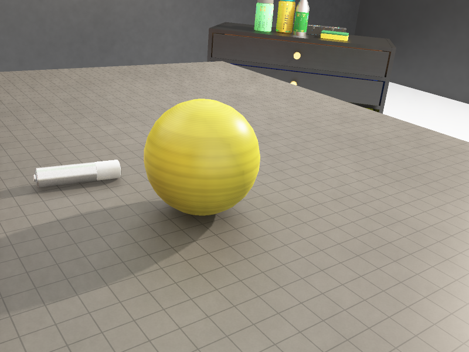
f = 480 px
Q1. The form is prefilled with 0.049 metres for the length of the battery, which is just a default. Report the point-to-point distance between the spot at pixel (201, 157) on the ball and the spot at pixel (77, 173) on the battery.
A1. I get 0.087 metres.

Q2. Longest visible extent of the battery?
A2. Around 0.045 metres long.

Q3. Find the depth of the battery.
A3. 0.26 metres or so.

